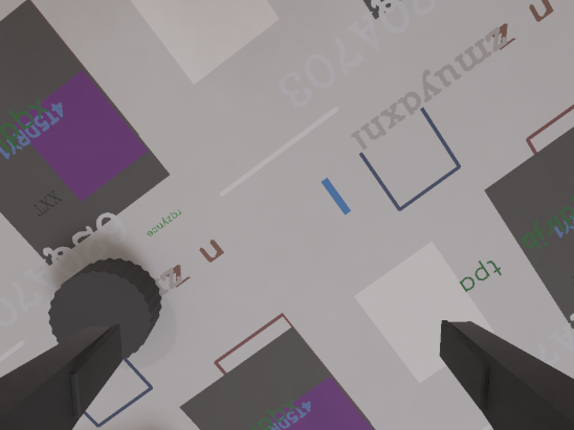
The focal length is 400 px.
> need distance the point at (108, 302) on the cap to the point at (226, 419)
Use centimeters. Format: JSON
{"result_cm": 11.6}
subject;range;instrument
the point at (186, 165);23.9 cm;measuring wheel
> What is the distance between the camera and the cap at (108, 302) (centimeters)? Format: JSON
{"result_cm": 22.9}
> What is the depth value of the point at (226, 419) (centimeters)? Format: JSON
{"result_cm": 27.5}
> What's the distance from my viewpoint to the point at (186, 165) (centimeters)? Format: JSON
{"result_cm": 23.9}
